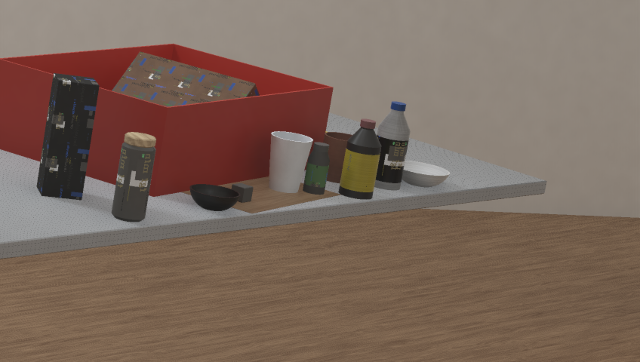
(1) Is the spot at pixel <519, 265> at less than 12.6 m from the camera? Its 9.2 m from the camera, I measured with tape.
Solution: Yep.
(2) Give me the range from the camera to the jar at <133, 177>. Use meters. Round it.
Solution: Around 5.2 m.
